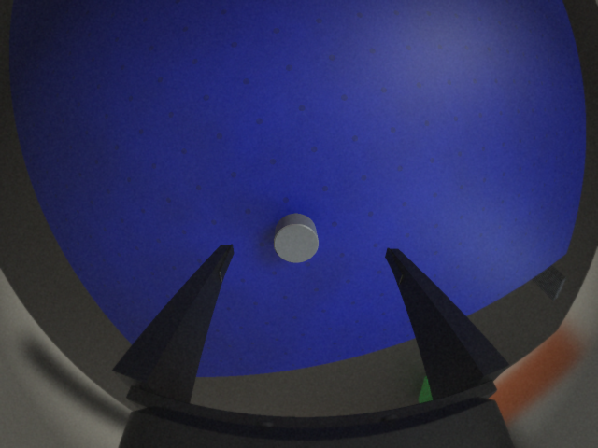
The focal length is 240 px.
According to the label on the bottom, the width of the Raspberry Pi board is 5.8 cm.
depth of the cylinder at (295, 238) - 16.7 cm.
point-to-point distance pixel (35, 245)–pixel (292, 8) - 271.1 cm.
